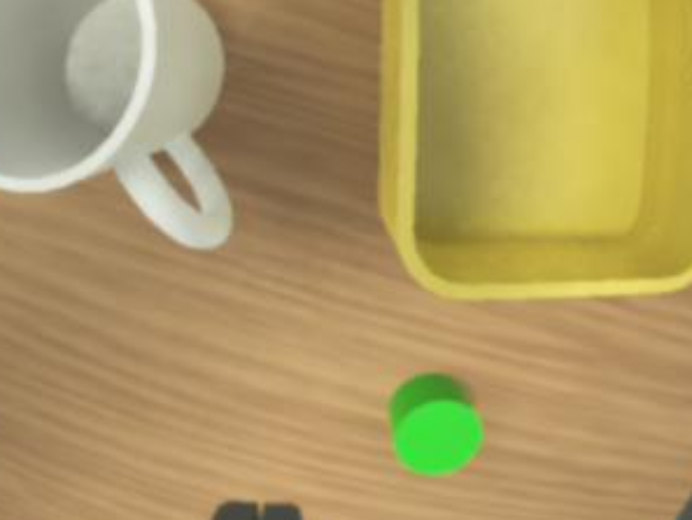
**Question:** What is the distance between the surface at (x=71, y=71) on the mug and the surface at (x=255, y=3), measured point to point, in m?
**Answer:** 0.079

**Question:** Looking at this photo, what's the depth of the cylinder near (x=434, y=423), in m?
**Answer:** 0.232

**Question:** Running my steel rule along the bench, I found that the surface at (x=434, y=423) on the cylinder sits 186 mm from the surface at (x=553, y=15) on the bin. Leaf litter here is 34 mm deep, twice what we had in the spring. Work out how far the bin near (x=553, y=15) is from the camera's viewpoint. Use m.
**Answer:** 0.225

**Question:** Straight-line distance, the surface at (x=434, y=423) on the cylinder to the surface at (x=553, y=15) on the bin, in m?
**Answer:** 0.186

